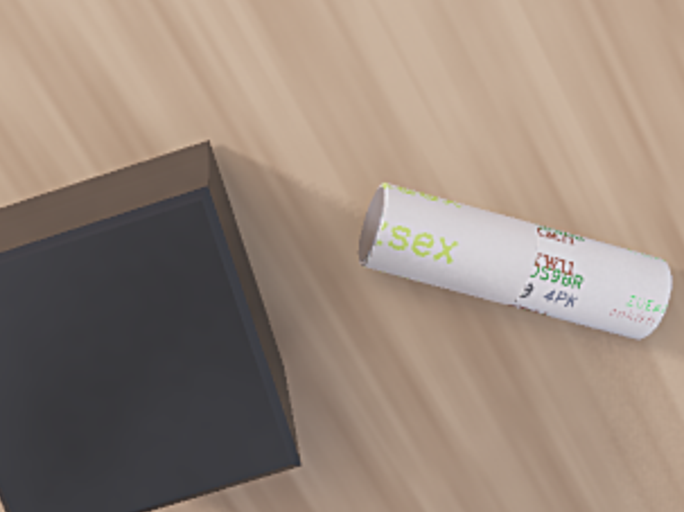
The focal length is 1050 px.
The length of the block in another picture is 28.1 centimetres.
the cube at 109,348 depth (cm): 13.9
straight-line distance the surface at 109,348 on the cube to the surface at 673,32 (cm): 10.7
